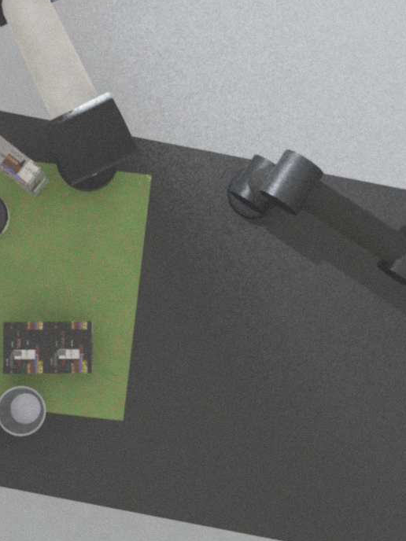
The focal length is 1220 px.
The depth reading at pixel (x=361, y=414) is 2.19 m.
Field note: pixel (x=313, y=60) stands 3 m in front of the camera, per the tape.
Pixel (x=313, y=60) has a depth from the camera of 3 m.
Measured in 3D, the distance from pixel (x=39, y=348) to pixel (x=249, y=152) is 1.07 m.
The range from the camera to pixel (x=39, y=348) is 2.08 m.
